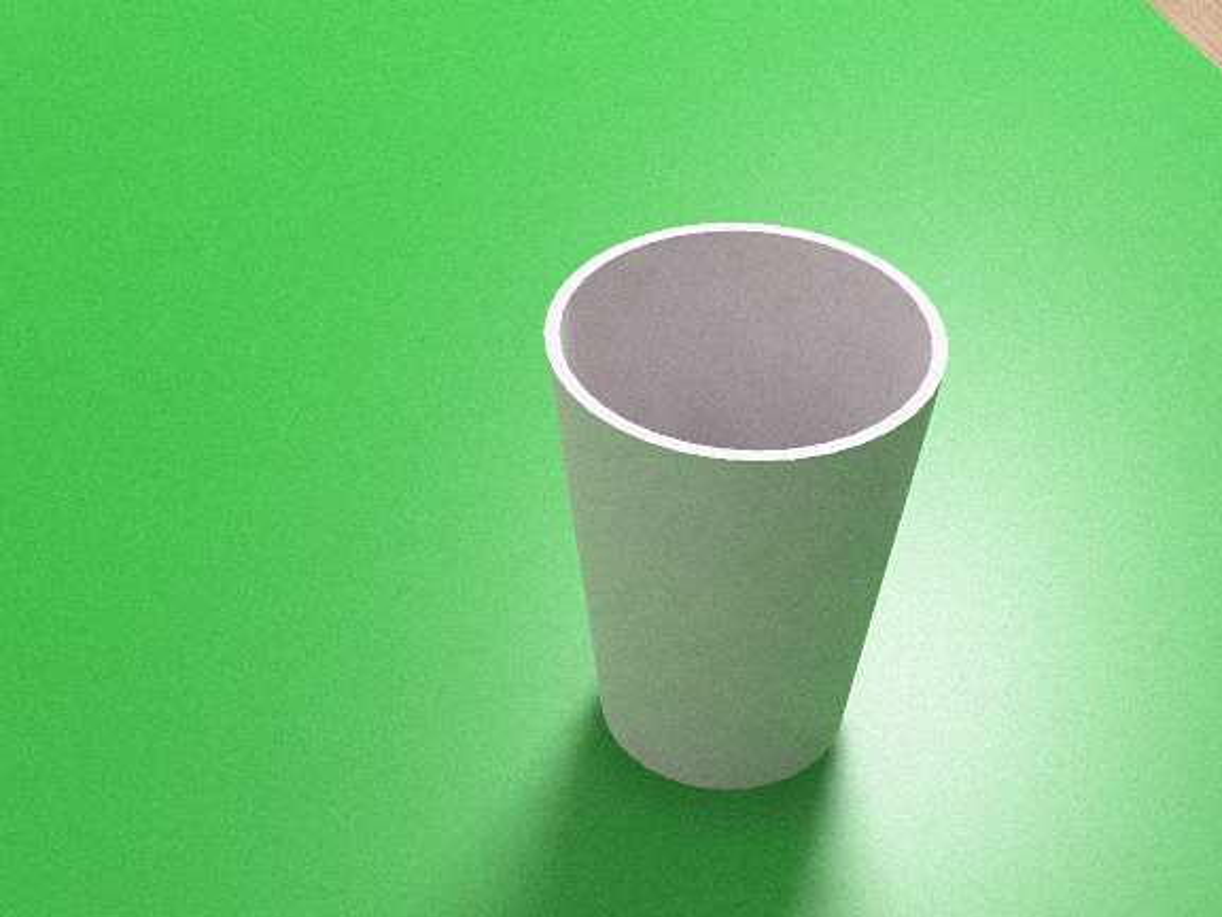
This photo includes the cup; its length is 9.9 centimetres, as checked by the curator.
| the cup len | 9.9 centimetres |
